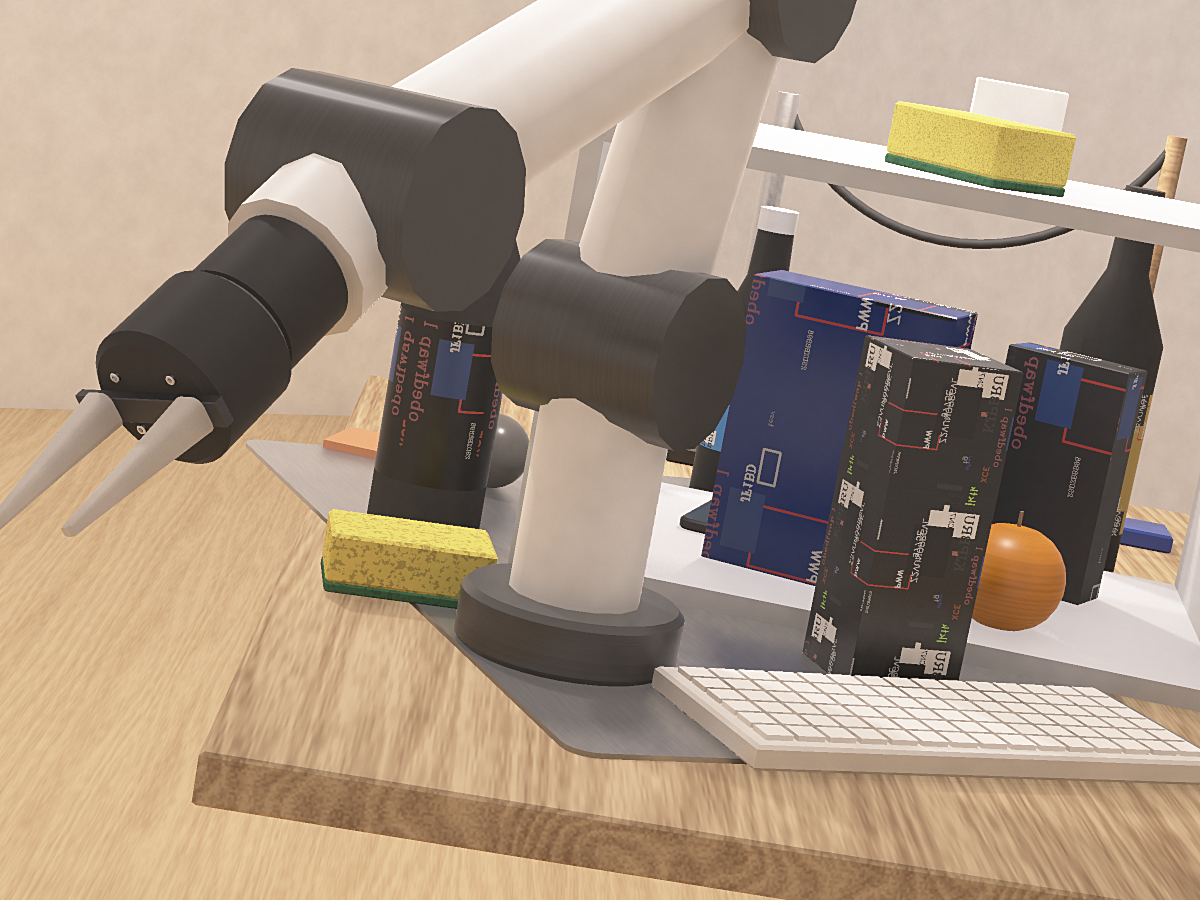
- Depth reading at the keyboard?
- 1.34 m
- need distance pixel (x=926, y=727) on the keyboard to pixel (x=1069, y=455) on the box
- 0.43 m
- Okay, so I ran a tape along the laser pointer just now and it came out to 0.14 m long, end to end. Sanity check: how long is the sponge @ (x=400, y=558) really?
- 0.09 m
